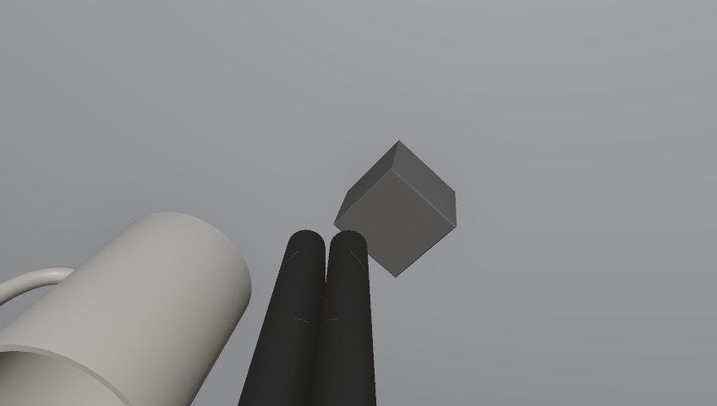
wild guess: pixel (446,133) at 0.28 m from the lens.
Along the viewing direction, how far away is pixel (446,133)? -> 0.25 m
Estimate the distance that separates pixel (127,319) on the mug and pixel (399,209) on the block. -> 0.12 m
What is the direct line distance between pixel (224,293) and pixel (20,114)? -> 0.15 m
